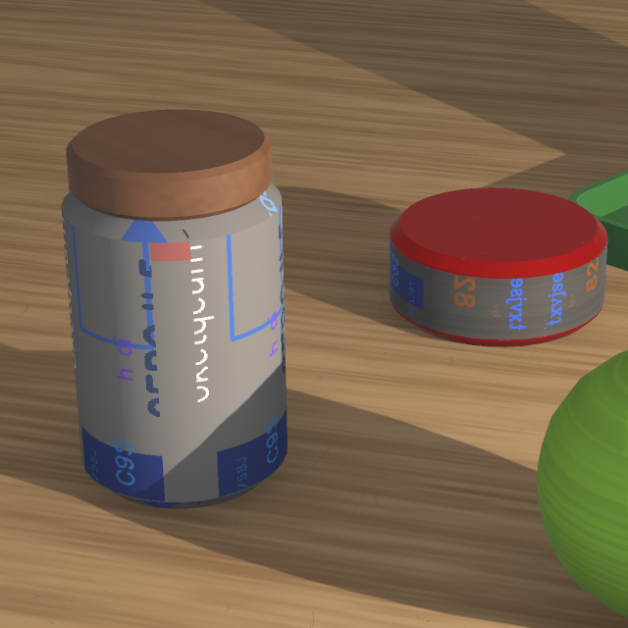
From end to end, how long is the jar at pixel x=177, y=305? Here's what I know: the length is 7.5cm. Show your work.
Real size = 7.5 cm, as given
Answer: 7.5 cm
